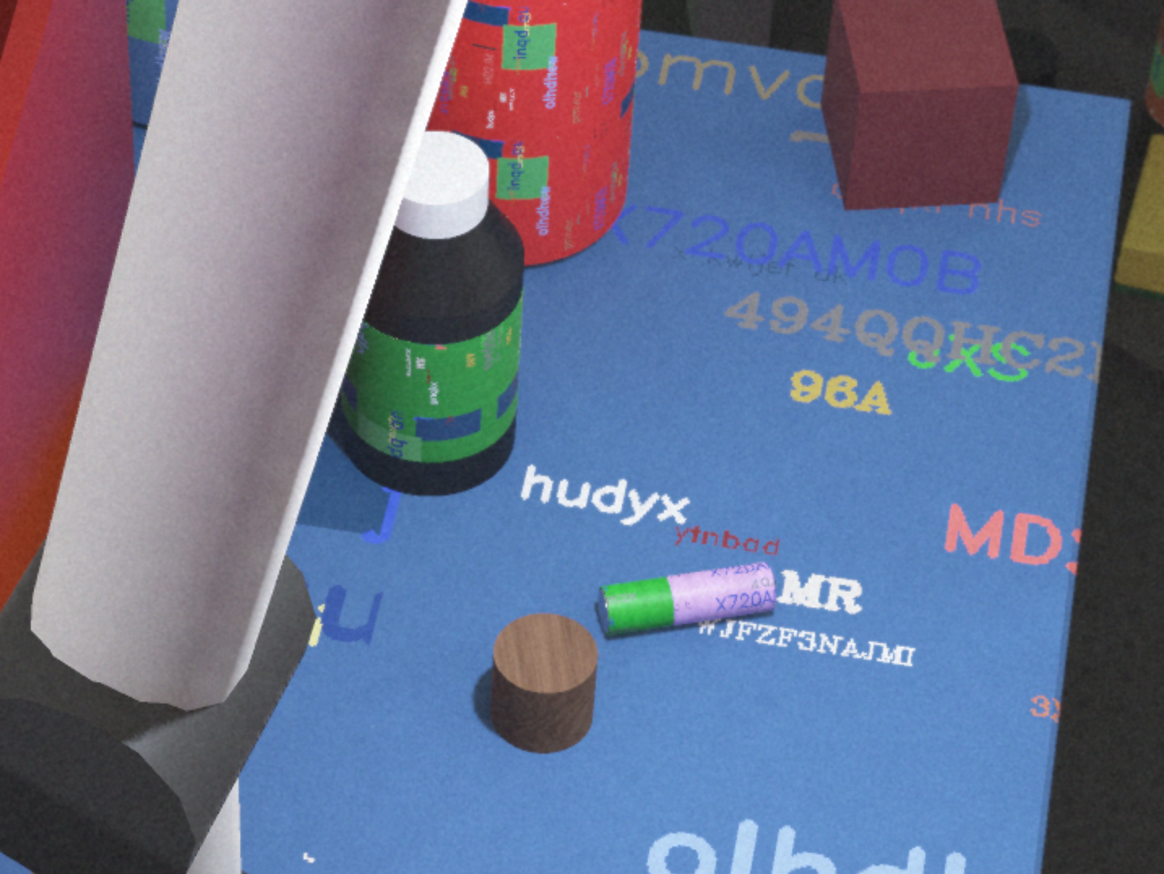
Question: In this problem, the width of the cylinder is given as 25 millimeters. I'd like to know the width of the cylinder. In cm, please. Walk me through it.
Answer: Real size = 2.5 cm, as given
No estimate is needed, so the answer is 2.5 cm.
